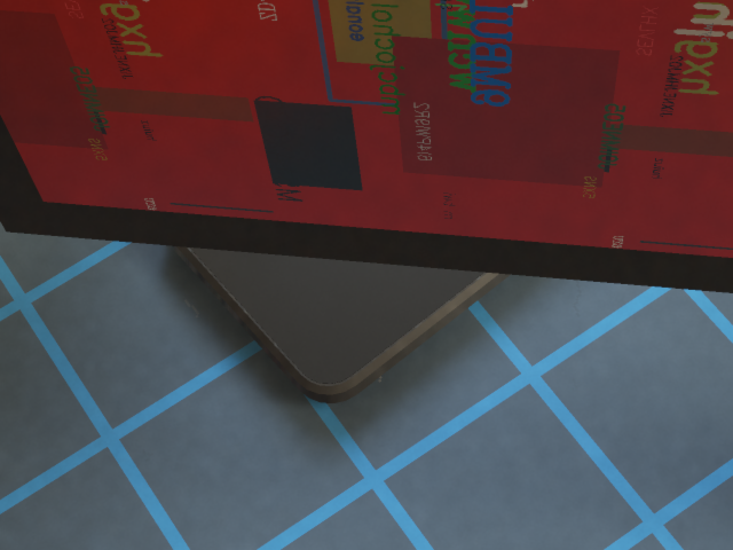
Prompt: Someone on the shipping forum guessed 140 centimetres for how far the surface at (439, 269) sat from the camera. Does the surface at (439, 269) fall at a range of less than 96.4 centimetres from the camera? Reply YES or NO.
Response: YES

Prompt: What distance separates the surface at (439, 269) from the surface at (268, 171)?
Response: The straight-line distance between the surface at (439, 269) and the surface at (268, 171) is 16 centimetres.

